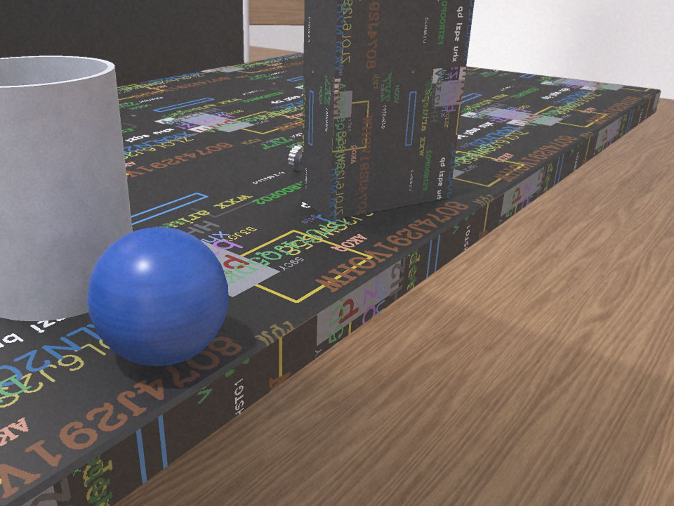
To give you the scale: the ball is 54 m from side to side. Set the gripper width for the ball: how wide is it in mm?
It looks closer to 54 millimeters, so I'd double-check that 54 m.

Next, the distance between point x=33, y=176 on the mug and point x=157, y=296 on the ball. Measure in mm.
84 millimeters

